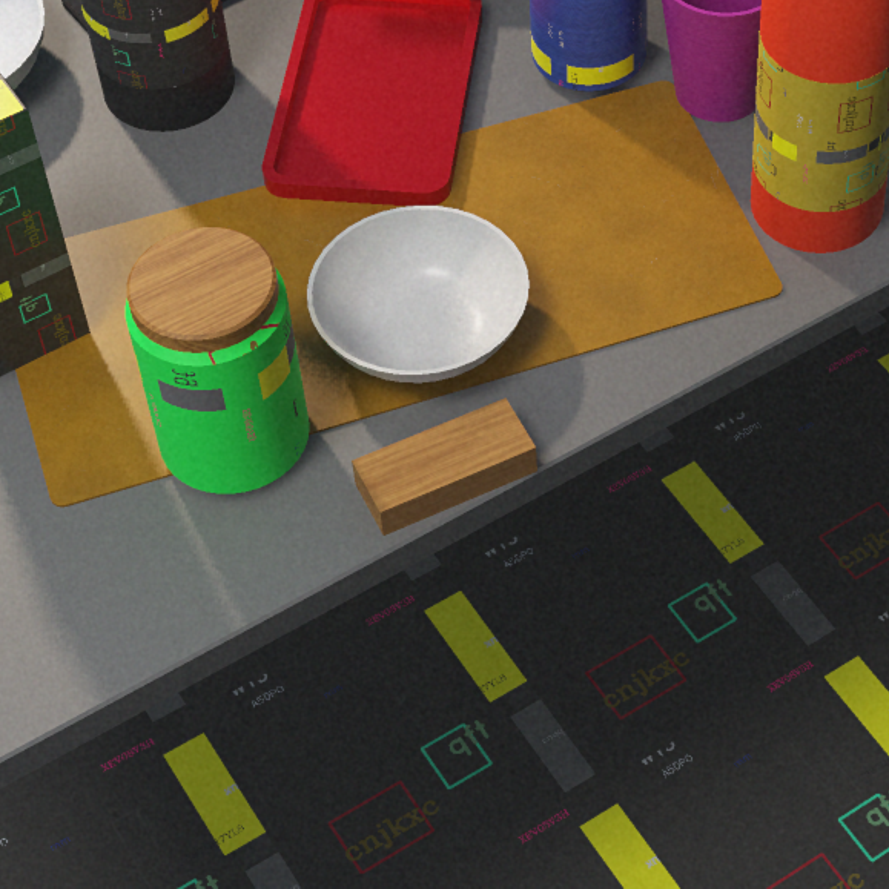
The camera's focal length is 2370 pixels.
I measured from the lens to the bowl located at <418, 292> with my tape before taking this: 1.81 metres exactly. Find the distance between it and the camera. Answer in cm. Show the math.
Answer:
Depth = 181.0 cm, as given
So the depth is 181.0 cm.
